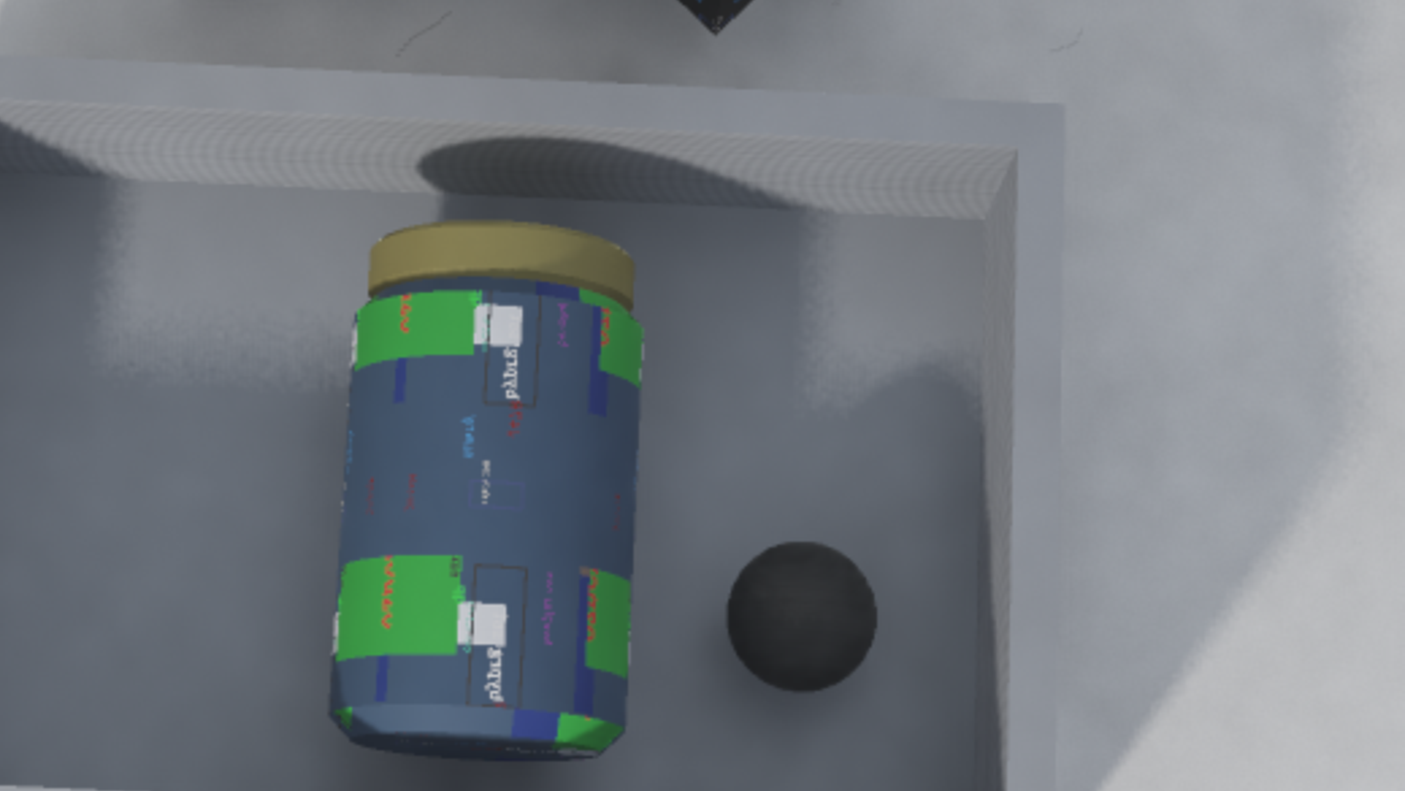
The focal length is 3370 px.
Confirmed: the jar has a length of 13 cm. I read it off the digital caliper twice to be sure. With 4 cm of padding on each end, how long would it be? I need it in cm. 21
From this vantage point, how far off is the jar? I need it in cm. 79
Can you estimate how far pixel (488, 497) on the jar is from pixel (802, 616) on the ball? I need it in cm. 8.6
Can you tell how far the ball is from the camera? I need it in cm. 81.8
